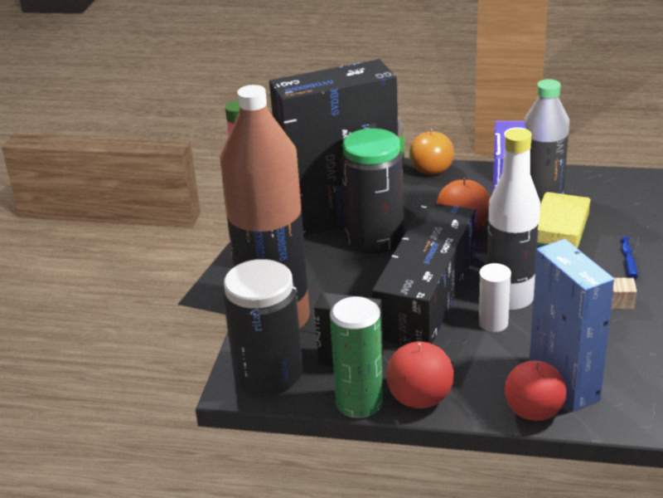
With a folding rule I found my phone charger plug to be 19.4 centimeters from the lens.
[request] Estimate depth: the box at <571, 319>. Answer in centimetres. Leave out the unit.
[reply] 113
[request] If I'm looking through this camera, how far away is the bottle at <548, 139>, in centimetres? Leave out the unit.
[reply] 146.9
